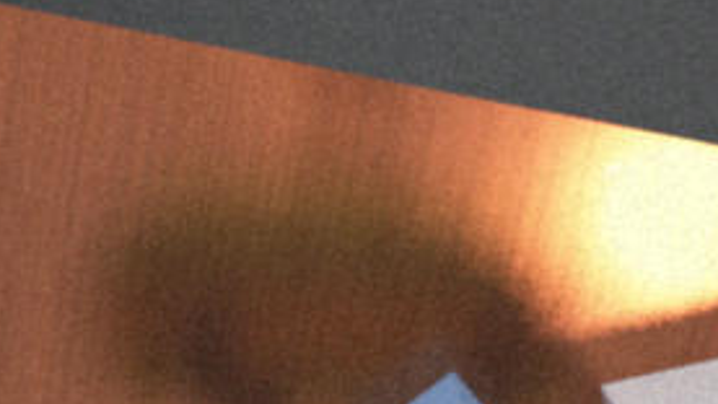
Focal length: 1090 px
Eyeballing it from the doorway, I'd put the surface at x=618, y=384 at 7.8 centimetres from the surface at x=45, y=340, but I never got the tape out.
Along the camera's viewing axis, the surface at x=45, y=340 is 16.7 centimetres out.
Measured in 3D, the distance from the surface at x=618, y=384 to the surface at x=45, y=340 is 8.8 centimetres.
